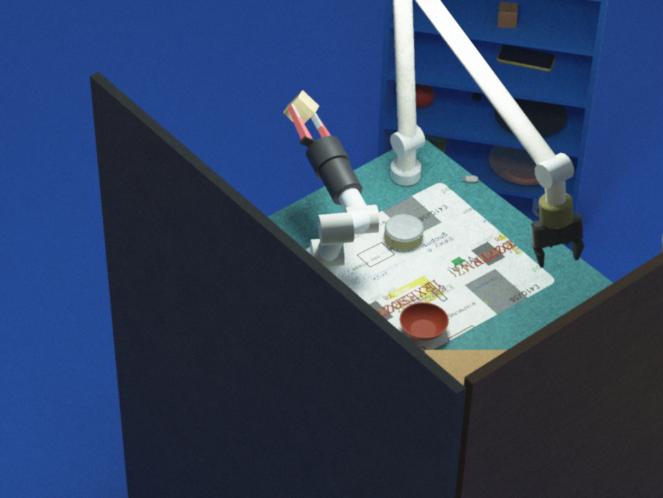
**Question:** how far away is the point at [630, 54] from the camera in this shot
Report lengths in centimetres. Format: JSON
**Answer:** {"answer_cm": 605}

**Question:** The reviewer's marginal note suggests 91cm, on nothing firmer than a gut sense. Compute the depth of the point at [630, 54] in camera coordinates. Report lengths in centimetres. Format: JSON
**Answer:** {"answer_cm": 605}

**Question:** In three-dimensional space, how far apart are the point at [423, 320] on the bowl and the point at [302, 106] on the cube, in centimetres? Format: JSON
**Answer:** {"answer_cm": 54}

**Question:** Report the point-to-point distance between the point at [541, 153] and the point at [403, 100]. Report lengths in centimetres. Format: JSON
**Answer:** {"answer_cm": 46}

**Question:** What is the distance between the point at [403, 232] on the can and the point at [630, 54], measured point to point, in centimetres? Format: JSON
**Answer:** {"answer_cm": 230}

